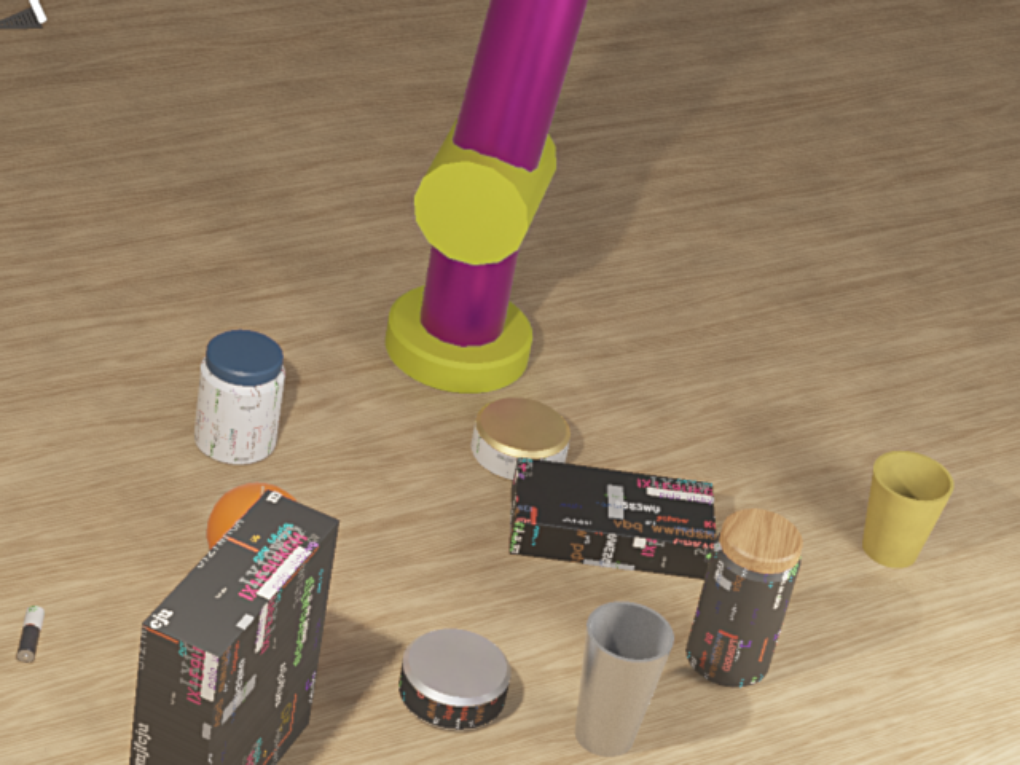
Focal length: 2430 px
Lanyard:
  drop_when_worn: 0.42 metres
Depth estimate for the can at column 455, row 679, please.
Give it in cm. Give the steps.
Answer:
Real size ≈ 8.4 cm
Opposite edges: (402, 668), (508, 691)
Size in pixels = √((508 − 402)² + (691 − 668)²) = 108 px
Distance from the camera = focal length × real size ÷ size in pixels = 2430 × 8.4 ÷ 108 = 189.0 cm
